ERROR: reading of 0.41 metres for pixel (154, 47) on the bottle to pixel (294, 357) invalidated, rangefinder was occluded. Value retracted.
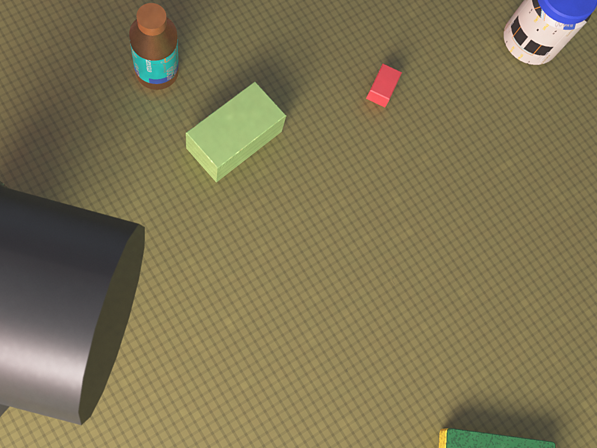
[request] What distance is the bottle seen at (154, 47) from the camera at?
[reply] 0.78 metres.
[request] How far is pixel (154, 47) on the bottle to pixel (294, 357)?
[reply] 0.356 metres.
